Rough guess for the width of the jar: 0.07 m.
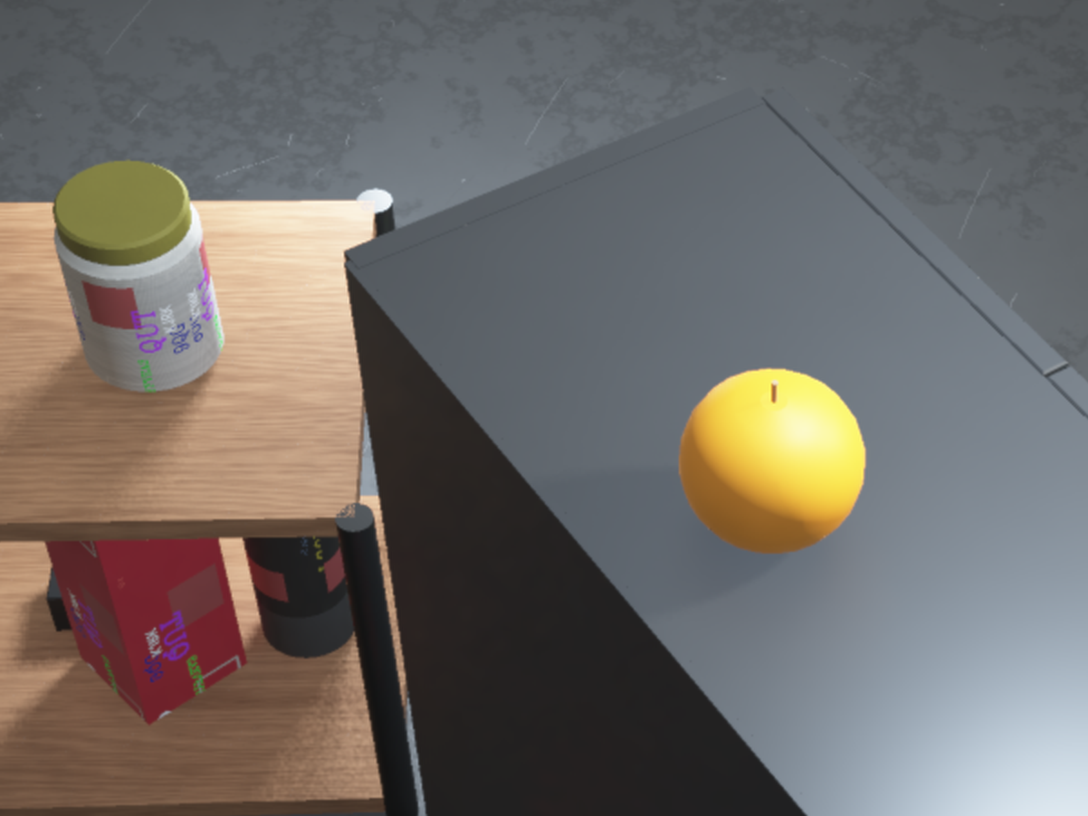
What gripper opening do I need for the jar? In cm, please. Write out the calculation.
Distance from the camera ≈ 130.2 cm
Opposite edges: (69, 293), (207, 258)
Apparent size = sqrt((207 - 69)^2 + (293 - 258)^2) = 142 px
Focal length ≈ 2480 px
Real size = distance from the camera * apparent size / focal length = 130.2 * 142 / 2480 = 7.5 cm
